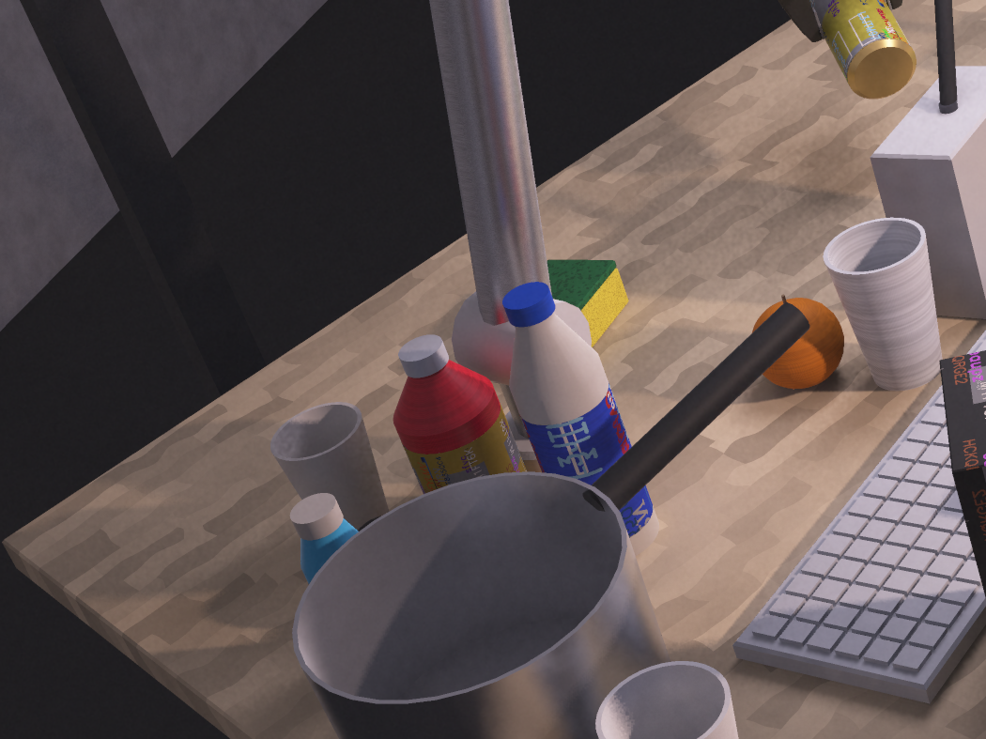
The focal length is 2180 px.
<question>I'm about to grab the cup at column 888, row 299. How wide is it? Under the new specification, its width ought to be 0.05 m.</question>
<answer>roughly 0.06 m</answer>
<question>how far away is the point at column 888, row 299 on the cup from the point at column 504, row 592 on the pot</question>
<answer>roughly 0.31 m</answer>
